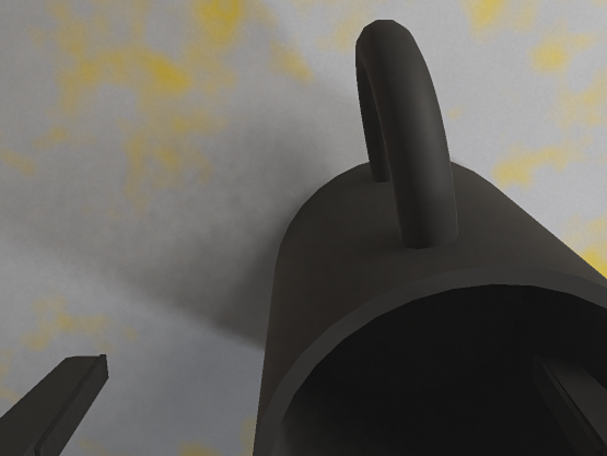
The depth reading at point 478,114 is 16 cm.
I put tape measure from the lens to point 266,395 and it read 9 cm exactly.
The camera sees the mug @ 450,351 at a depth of 16 cm.
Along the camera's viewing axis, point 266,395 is 9 cm out.
